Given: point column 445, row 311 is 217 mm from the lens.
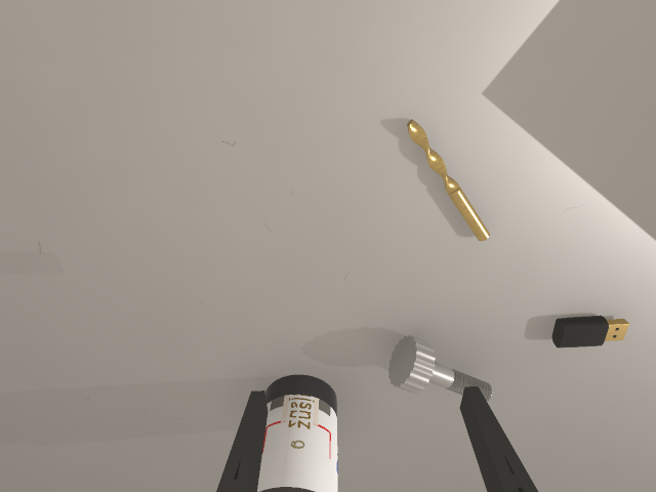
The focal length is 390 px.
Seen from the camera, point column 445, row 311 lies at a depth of 217 mm.
